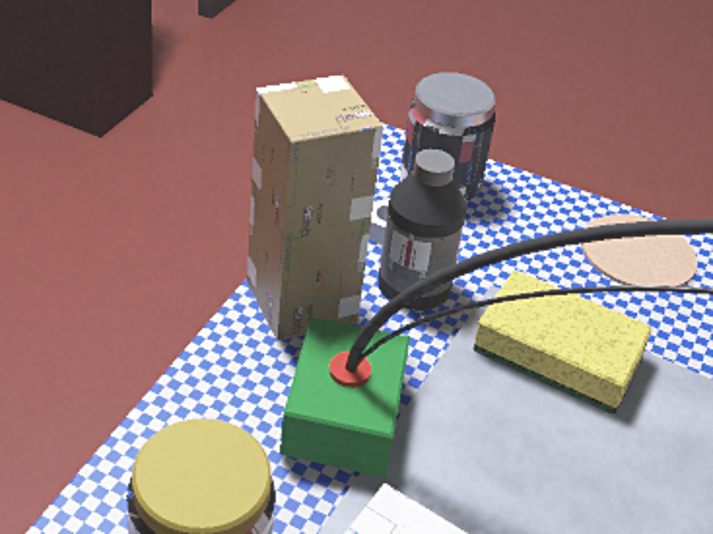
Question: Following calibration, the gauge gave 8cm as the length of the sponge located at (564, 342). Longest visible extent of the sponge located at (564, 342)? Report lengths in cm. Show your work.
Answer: Physical size = 8.0 cm (from the question)
There's nothing to calculate: the length is 8.0 cm.
